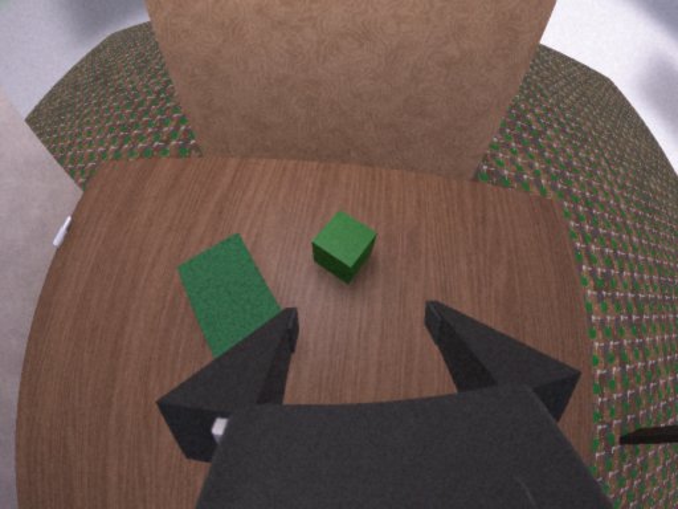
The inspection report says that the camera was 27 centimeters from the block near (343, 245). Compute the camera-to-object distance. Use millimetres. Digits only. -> 270
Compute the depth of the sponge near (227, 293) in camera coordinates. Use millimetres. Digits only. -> 251
